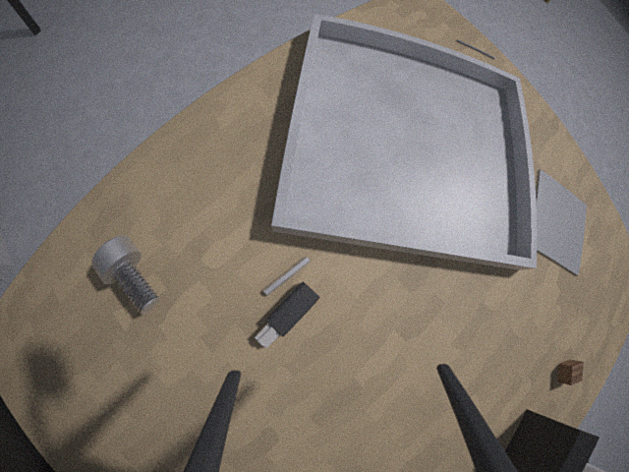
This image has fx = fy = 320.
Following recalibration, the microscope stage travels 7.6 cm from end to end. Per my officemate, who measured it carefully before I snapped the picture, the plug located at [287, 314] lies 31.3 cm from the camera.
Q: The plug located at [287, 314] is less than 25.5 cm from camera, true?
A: Nope.
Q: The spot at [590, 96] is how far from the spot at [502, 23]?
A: About 111.5 cm.
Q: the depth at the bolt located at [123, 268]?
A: About 28 cm.
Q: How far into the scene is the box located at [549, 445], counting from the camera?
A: About 26.3 cm.
